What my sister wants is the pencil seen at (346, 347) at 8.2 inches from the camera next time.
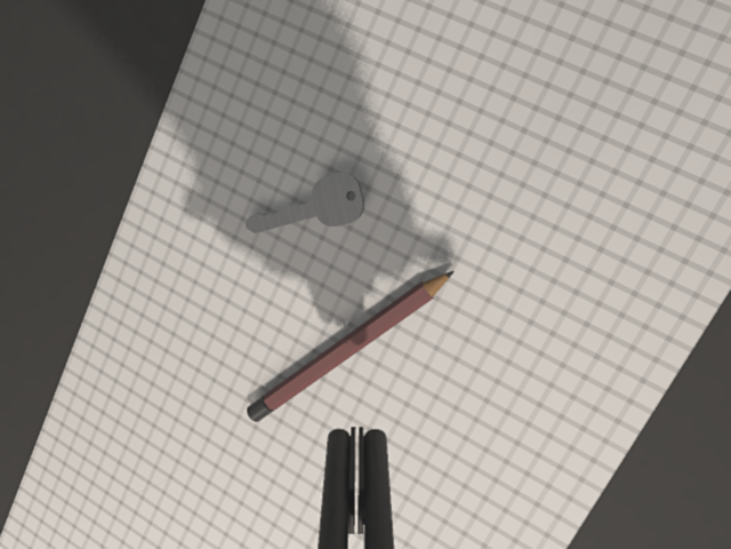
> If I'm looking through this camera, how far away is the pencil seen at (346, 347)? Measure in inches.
Depth: 8.9 inches.
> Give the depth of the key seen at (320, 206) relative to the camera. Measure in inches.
8.9 inches or so.
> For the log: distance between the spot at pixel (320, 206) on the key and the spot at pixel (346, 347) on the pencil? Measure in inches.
Approximately 2.3 inches.
